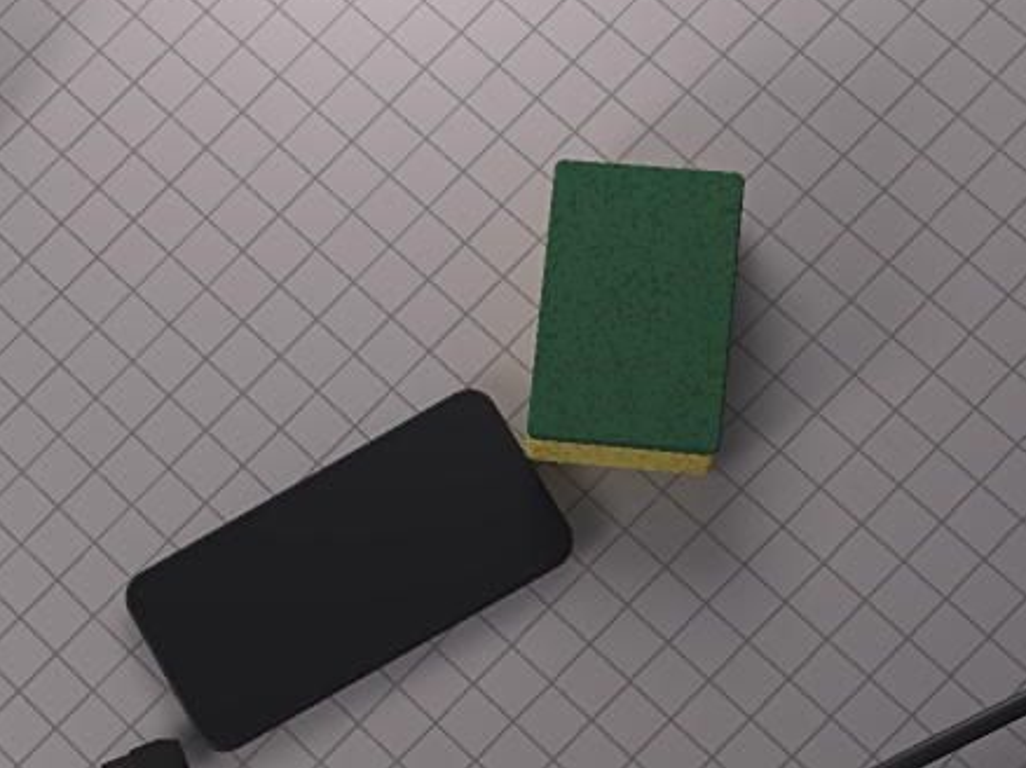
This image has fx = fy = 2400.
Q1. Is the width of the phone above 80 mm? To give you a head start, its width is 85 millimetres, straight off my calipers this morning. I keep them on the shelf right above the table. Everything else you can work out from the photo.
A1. Yes.

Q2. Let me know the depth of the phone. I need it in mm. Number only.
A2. 1009

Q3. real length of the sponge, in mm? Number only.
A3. 125

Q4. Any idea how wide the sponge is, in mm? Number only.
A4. 76

